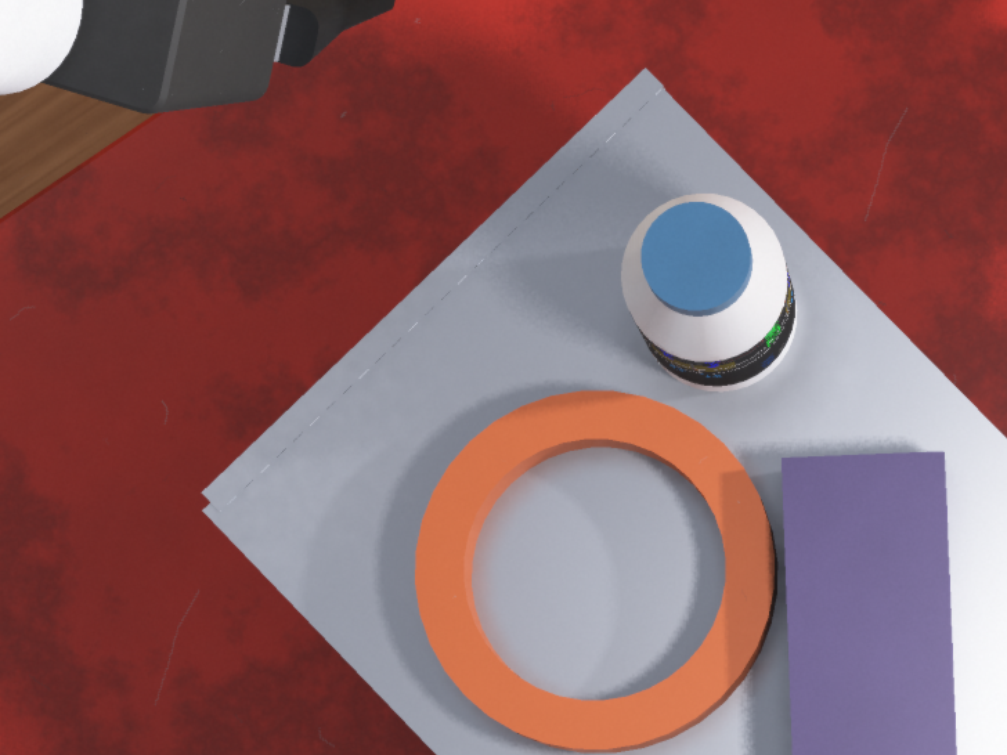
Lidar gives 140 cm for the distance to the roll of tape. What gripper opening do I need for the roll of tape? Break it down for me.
Depth = 140.0 cm (as stated)
Edges: (415, 572), (776, 572)
Span in pixels = 776 - 415 = 361 px
Focal length ≈ 5470 px
Real span = depth × span in pixels / focal length = 140.0 × 361 / 5470 = 9.2 cm
